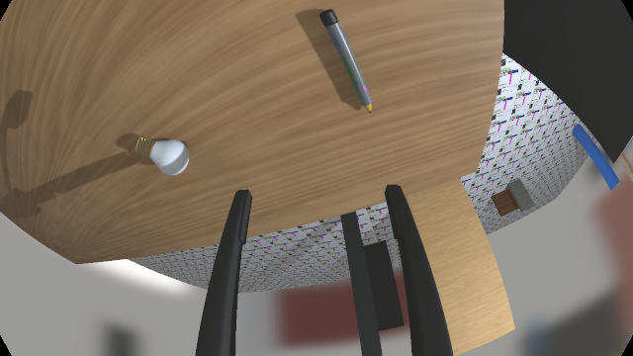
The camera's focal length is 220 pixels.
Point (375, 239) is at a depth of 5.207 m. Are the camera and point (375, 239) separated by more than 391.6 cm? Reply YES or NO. YES
